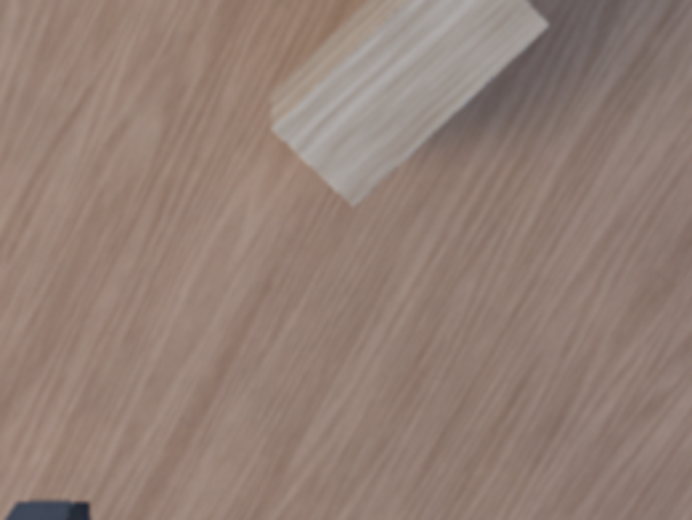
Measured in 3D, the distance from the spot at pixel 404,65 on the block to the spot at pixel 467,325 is 6 inches.
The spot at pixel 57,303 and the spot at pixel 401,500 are 7 inches apart.
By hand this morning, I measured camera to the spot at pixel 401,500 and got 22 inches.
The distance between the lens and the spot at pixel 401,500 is 22 inches.
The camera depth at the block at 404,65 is 17 inches.
